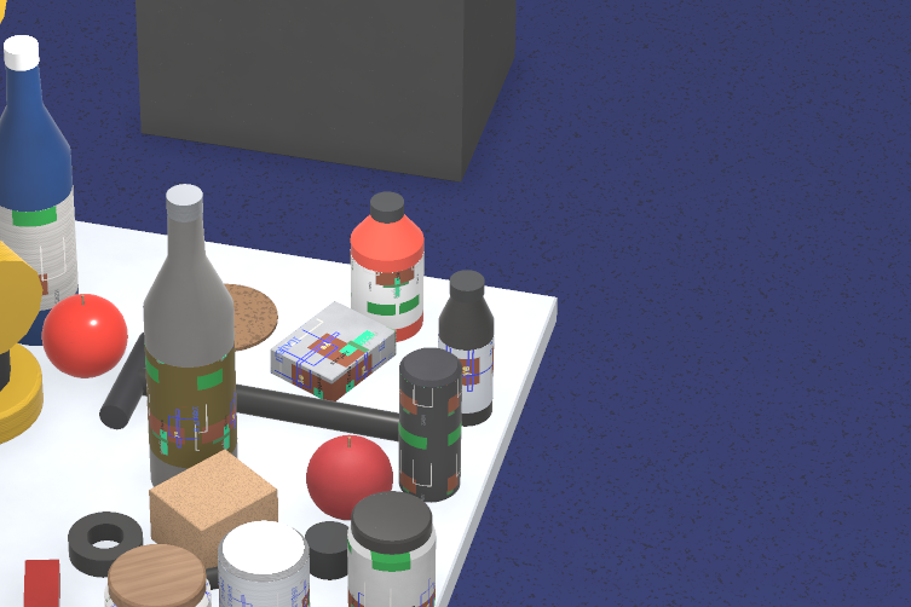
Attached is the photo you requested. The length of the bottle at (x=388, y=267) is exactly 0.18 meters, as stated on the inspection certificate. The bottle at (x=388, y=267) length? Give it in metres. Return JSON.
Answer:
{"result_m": 0.18}
